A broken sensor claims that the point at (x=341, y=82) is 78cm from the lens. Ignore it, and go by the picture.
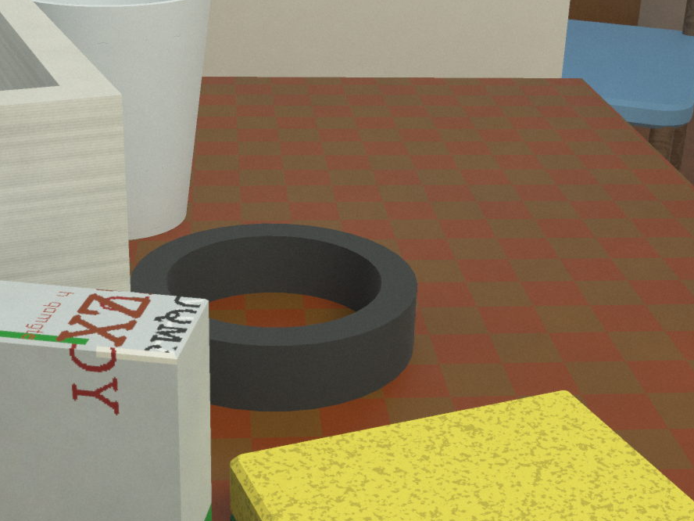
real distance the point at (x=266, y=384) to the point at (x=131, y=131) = 15cm
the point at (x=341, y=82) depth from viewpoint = 74.1cm
